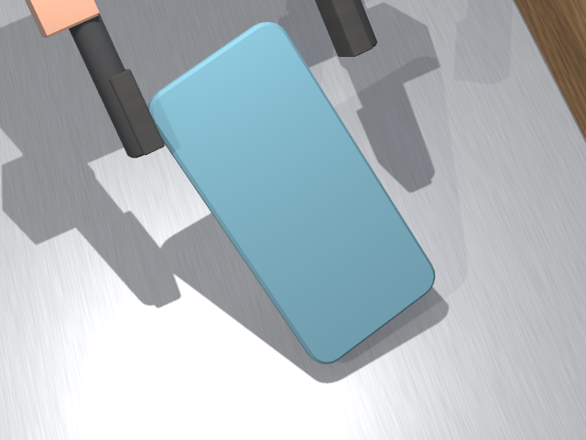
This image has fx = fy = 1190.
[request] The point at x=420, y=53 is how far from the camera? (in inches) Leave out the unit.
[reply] 26.3
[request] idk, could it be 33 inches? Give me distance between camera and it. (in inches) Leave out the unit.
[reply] 26.3
